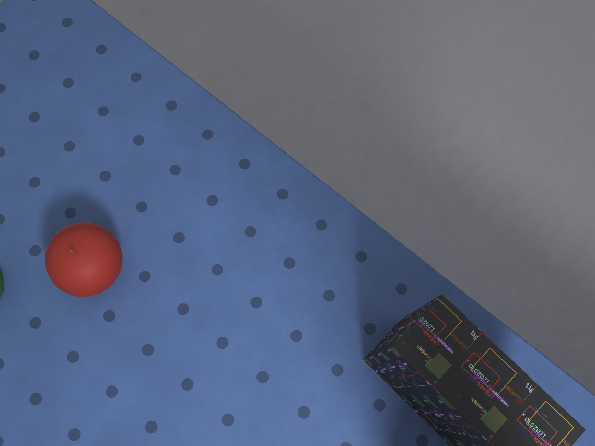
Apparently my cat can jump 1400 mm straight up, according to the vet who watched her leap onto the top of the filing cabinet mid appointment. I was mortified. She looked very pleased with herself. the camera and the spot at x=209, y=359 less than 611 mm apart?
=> no
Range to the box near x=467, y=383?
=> 559 mm
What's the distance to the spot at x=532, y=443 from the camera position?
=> 548 mm
